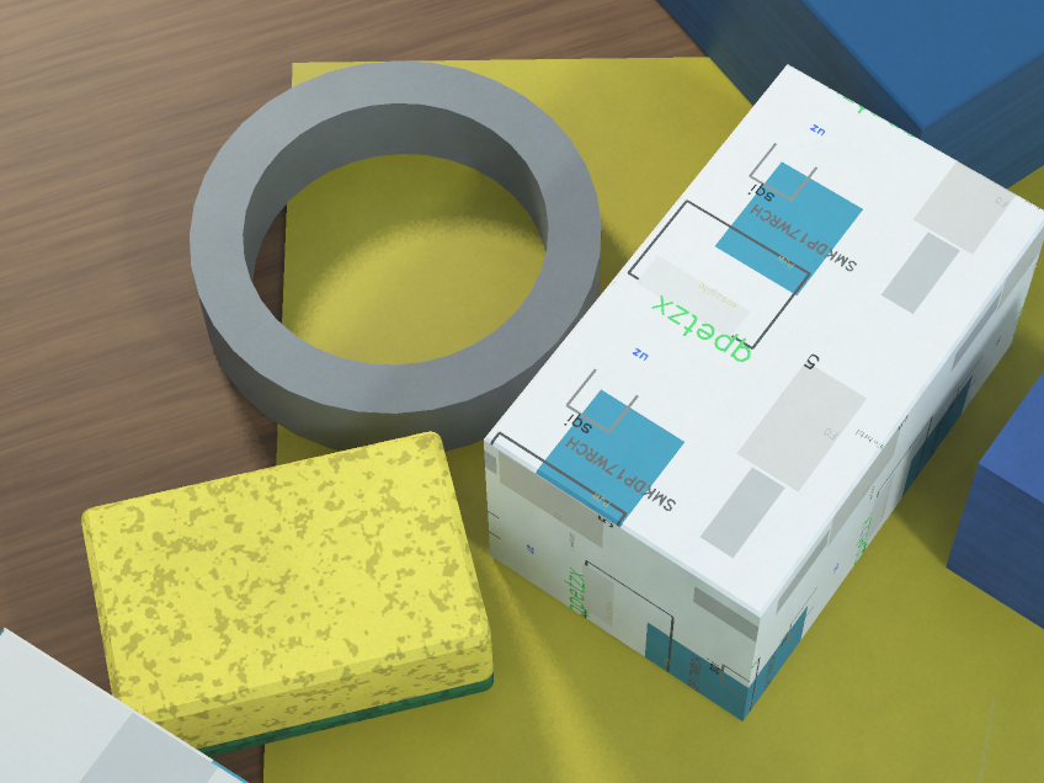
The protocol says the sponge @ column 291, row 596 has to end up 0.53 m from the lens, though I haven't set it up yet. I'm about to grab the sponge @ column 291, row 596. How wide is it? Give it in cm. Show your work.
Depth ≈ 59.3 cm
Edge pixels: (104, 642), (472, 559)
Size in pixels = √((472 - 104)² + (642 - 559)²) = 377 px
Focal length ≈ 2620 px
True size = depth × size in pixels / focal length = 59.3 × 377 / 2620 = 8.5 cm
